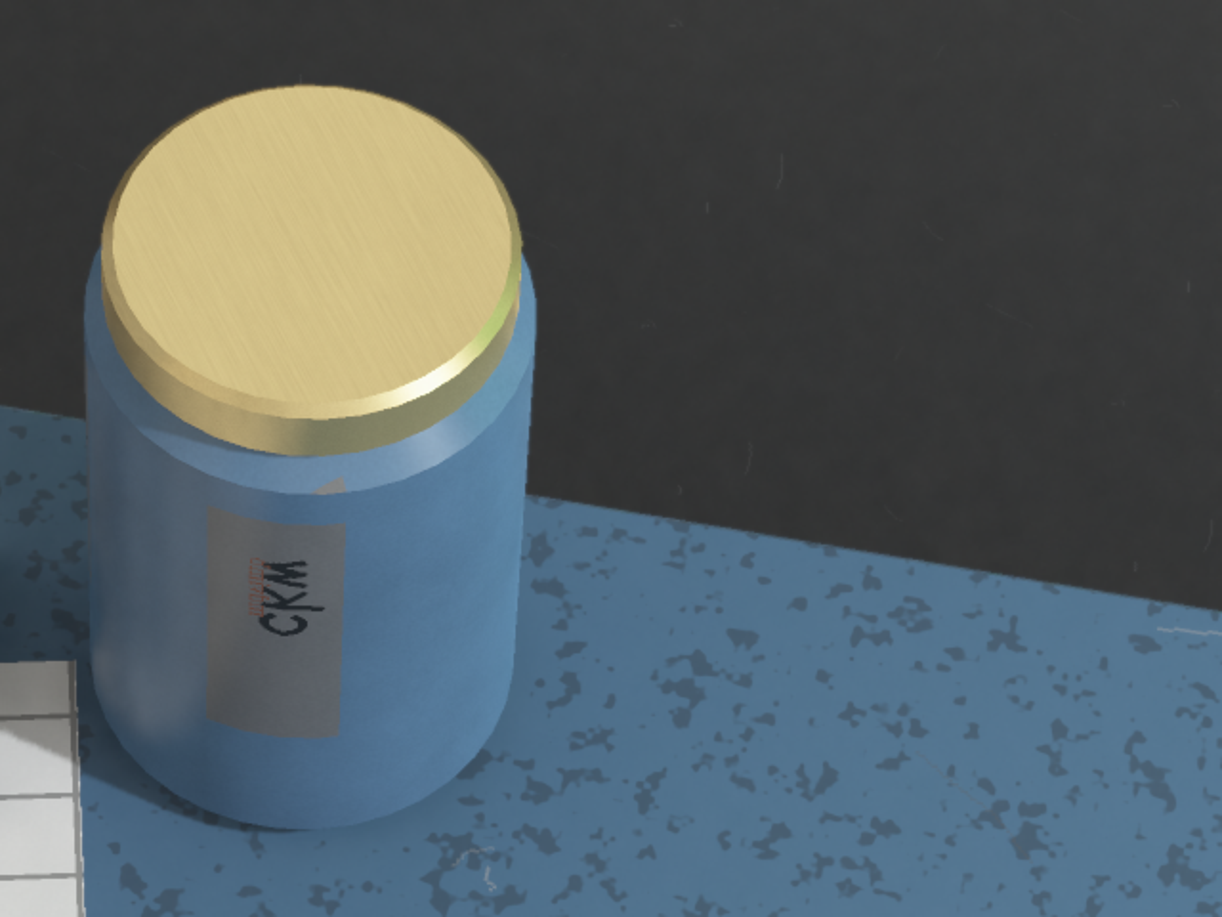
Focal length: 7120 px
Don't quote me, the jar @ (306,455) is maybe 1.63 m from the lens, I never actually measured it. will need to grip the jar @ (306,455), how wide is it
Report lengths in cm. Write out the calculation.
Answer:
Depth ≈ 128.9 cm
Edges: (86, 457), (526, 457)
Span in pixels = 526 − 86 = 440 px
True span = depth × span in pixels ÷ focal length = 128.9 × 440 ÷ 7120 = 8.0 cm
